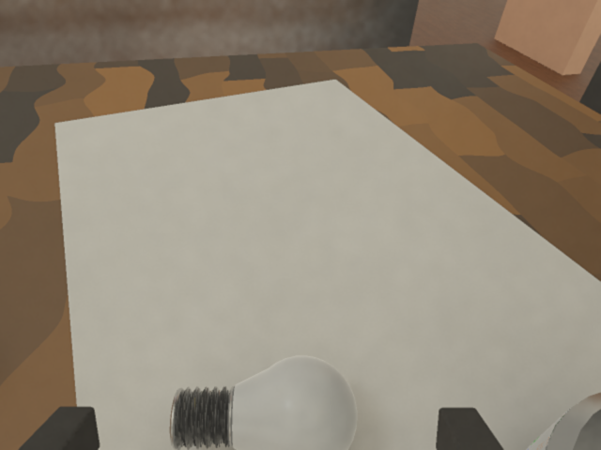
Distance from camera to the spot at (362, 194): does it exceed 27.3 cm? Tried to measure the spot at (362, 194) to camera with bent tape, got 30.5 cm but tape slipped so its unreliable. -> No.
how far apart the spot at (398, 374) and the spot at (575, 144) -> Around 23.6 cm.
